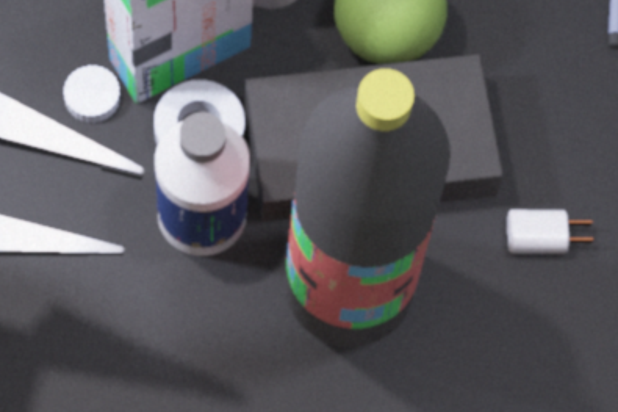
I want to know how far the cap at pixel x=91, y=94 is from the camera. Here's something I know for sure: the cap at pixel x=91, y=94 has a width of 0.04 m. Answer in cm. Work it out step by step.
Real size = 4.0 cm (from the question)
Endpoints: (64, 93), (118, 93)
Size in pixels = 118 - 64 = 54 px
Focal length ≈ 2090 px
Depth = focal length * real size / size in pixels = 2090 * 4.0 / 54 = 154.8 cm
